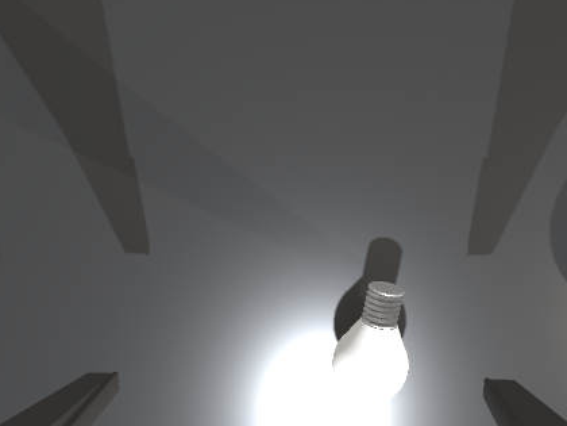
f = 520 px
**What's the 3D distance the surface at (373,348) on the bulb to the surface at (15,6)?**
15.3 cm.

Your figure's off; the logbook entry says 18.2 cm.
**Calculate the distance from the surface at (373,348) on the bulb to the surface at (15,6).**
18.2 cm.

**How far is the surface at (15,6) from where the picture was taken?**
20.2 cm.

